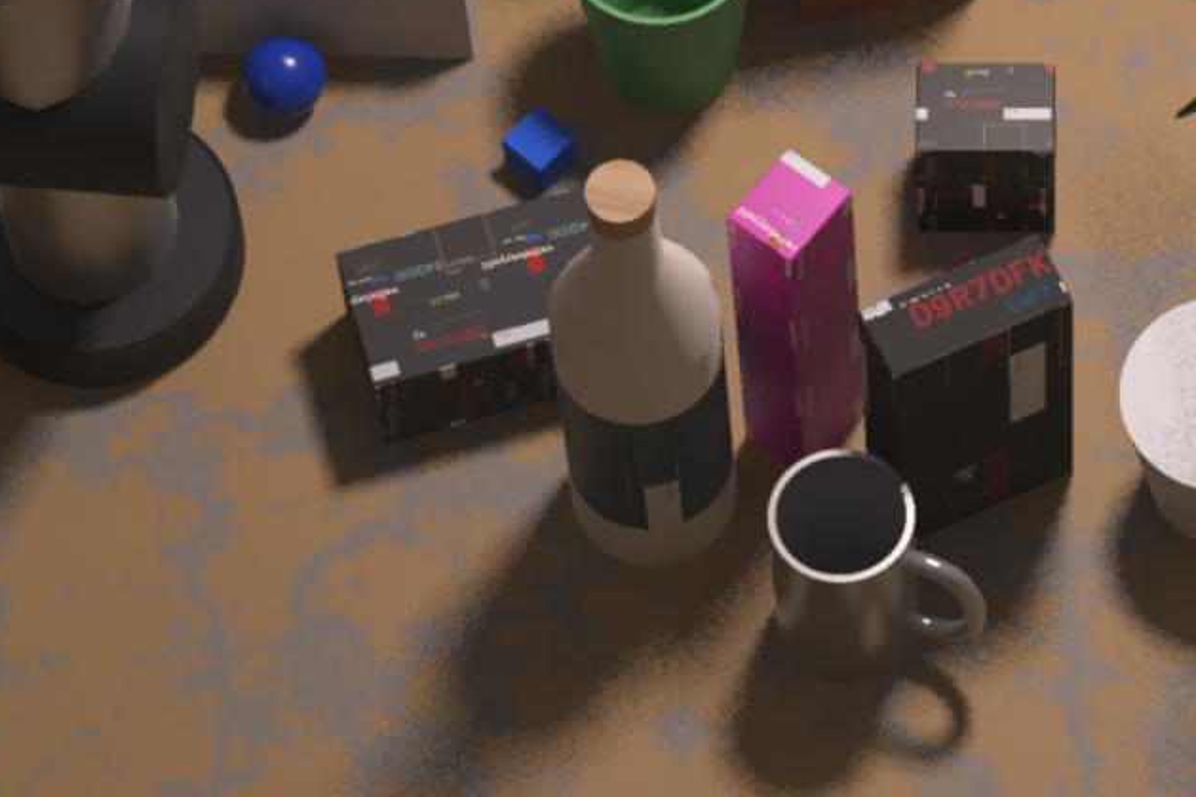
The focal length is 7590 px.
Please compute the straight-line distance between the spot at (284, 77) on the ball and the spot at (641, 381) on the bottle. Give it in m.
0.33 metres.

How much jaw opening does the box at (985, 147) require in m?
0.06 metres.

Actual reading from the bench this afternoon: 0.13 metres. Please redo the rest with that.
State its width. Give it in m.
0.13 metres.

